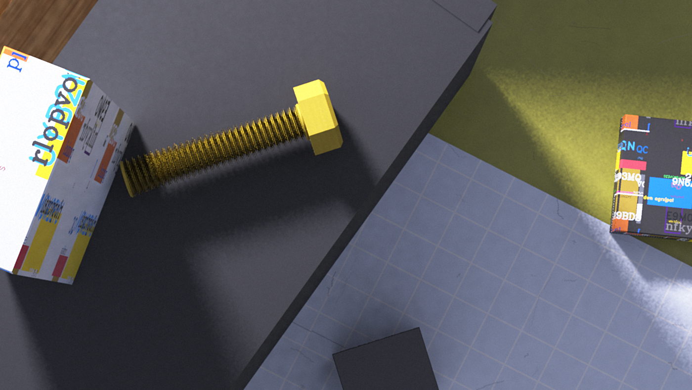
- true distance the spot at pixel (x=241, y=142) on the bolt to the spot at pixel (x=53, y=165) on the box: 7.7 inches.
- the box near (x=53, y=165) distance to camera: 37.9 inches.
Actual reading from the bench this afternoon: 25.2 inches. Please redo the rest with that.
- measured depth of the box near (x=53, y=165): 25.2 inches.
